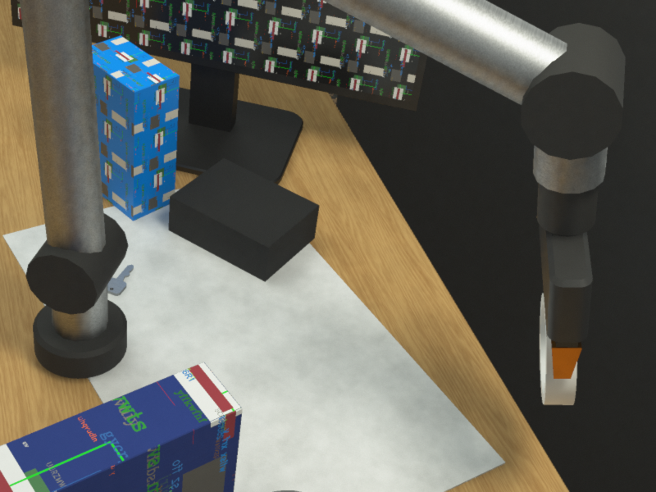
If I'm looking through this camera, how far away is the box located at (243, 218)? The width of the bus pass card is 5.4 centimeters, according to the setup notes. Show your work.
True span: about 14.8 cm
Opposite edges: (181, 188), (301, 248)
Apparent span = sqrt((301 - 181)^2 + (248 - 188)^2) = 134 px
Focal length: about 1070 px
Depth = focal length * true span / apparent span = 1070 * 14.8 / 134 = 118.2 cm
